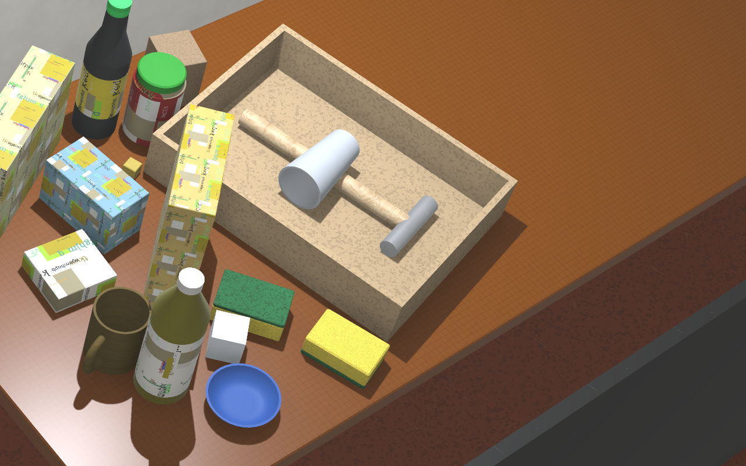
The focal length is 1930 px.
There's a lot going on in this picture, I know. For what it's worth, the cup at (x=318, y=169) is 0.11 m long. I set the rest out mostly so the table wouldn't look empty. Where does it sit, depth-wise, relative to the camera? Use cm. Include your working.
Actual span ≈ 11.0 cm (given)
Edges: (288, 199), (352, 135)
Apparent span = √((352 − 288)² + (199 − 135)²) = 91 px
Depth = focal length × actual span ÷ apparent span = 1930 × 11.0 ÷ 91 = 233.3 cm
